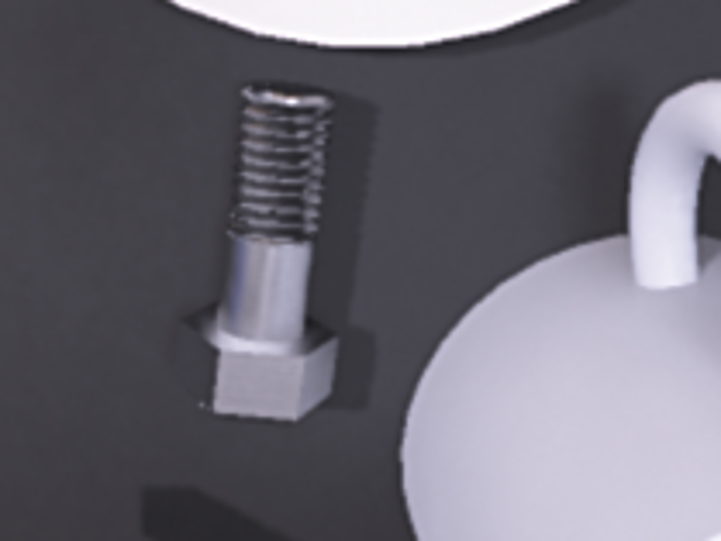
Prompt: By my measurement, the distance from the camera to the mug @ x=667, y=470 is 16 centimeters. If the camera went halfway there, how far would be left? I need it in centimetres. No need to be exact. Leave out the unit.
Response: 8

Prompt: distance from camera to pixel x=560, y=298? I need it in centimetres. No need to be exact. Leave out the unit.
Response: 22

